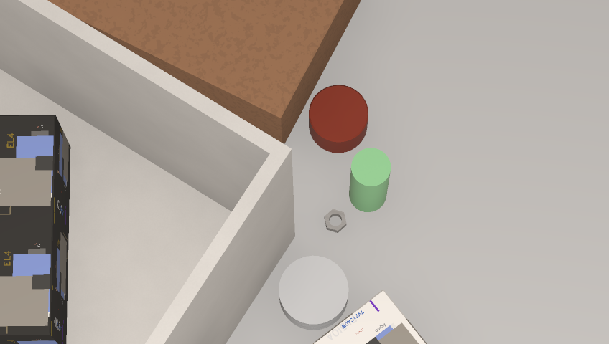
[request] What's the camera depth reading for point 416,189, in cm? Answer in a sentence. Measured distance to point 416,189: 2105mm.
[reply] The stated value is 210.5 centimetres.
